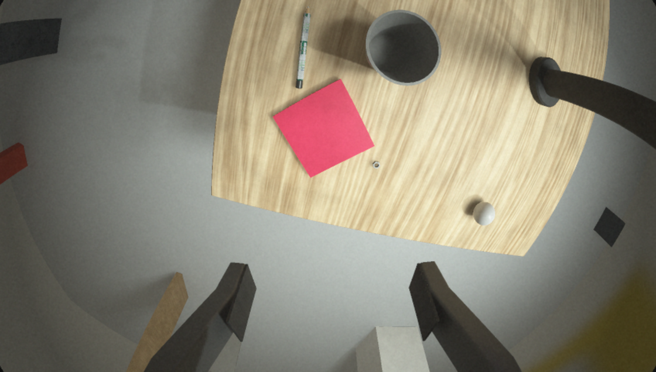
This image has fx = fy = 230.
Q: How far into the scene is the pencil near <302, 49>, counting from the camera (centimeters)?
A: 25.2 cm.
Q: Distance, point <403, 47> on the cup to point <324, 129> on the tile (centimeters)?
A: 15.3 cm.
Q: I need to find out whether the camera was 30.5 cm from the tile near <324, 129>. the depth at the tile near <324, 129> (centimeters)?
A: 30 cm.
